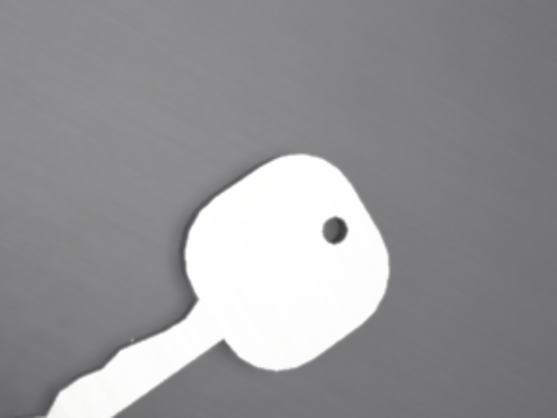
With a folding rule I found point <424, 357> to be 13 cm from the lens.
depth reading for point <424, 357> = 13 cm
